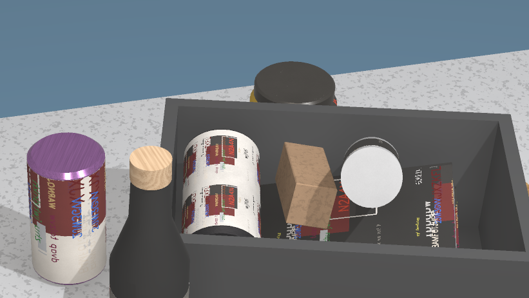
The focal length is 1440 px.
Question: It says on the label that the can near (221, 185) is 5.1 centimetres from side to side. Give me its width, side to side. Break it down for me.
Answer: Physical size ≈ 5.1 cm, as given
There's nothing to calculate: the width is 5.1 cm.
